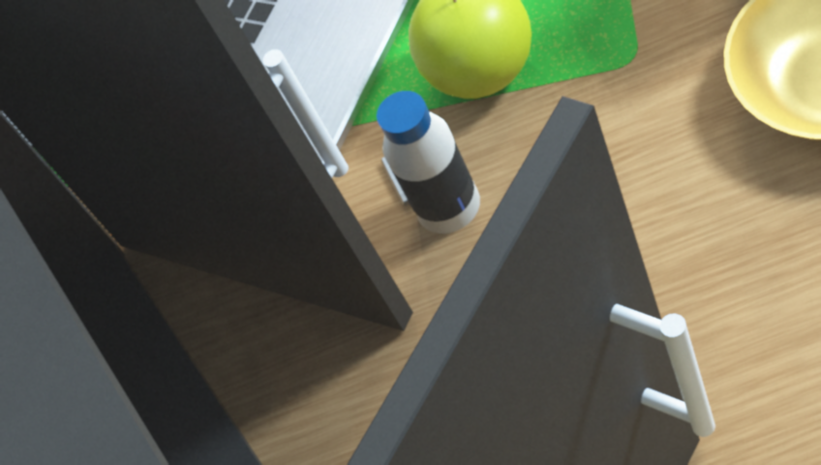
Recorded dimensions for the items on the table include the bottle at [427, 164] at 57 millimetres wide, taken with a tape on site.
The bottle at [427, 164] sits 1232 millimetres from the camera.
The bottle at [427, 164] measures 57 millimetres across.
